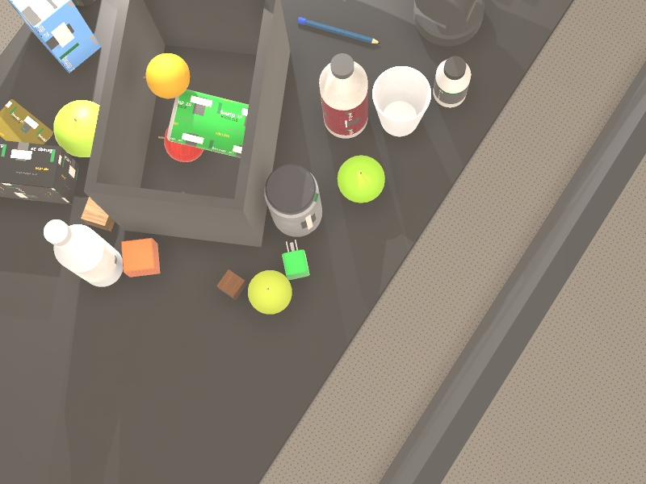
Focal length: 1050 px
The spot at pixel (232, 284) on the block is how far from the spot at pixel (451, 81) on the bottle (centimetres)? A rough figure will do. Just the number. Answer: 41
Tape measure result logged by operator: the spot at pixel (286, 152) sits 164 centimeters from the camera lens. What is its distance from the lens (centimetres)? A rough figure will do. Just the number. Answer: 164
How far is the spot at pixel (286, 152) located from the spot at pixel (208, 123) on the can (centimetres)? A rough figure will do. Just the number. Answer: 17
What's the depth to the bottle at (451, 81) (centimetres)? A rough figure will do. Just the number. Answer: 156
